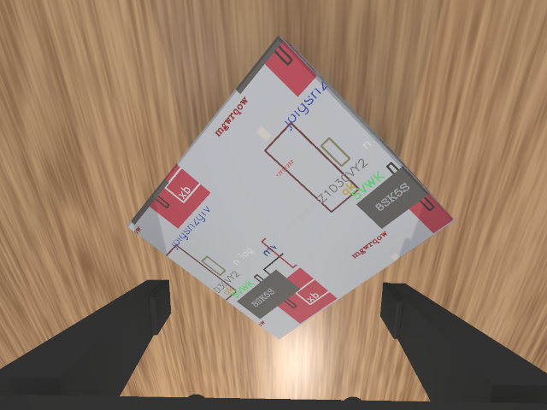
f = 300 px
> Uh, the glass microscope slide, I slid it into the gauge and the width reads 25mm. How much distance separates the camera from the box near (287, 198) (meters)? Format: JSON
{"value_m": 0.116}
